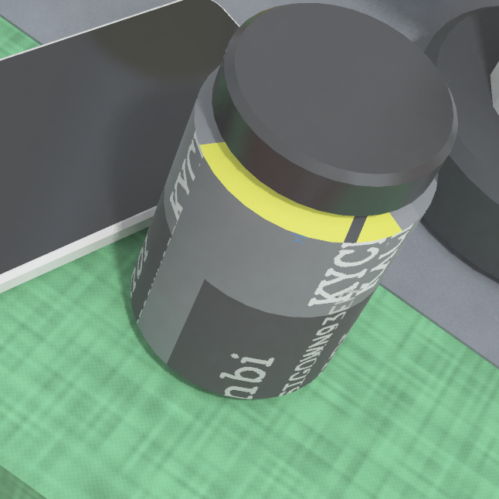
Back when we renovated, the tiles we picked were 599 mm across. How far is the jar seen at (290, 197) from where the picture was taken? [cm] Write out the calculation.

Actual size ≈ 6.1 cm
Endpoints: (174, 158), (402, 247)
Size in the image = √((402 − 174)² + (247 − 158)²) = 245 px
Focal length ≈ 1260 px
Depth = focal length × actual size / size in the image = 1260 × 6.1 / 245 = 31.4 cm
